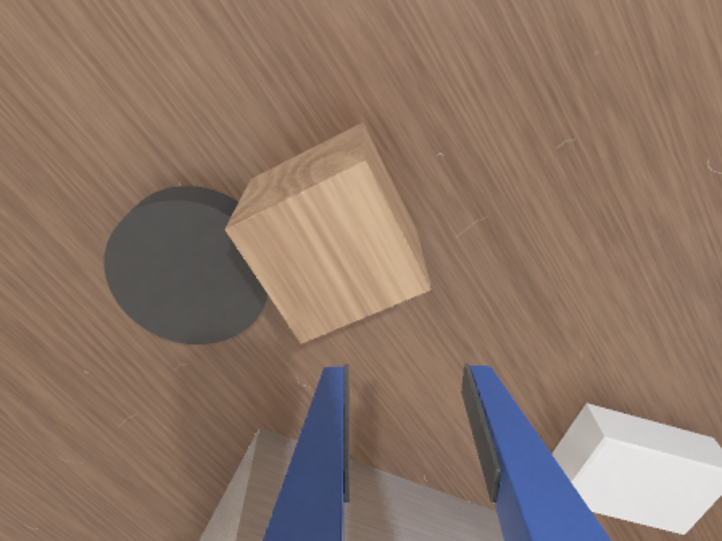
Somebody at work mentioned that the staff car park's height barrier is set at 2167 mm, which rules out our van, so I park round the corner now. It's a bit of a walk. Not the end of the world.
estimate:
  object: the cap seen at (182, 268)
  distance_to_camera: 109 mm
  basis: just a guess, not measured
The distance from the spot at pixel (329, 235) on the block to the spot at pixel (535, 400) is 135 mm.
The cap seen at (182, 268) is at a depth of 187 mm.
